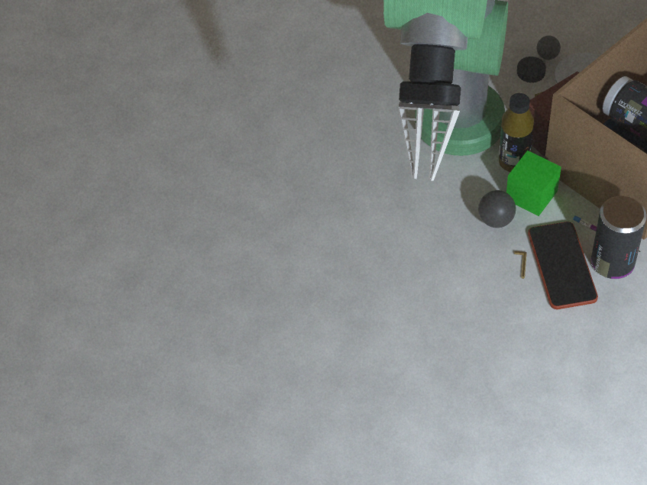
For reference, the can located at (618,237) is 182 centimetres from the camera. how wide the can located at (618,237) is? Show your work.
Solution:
Distance = 182.0 cm (given)
Edges: (596, 233), (640, 242)
Size in the image = sqrt((640 - 596)^2 + (242 - 233)^2) = 45 px
Focal length ≈ 1280 px
Real size = distance * size in the image / focal length = 182.0 * 45 / 1280 = 6.4 cm
